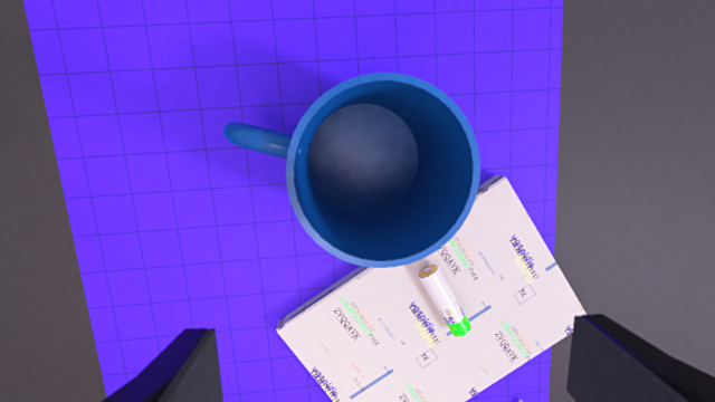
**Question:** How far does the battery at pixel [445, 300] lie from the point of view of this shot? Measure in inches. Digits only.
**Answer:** 9.2

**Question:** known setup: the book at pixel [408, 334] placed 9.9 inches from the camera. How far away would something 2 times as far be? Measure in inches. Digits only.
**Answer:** 19.8

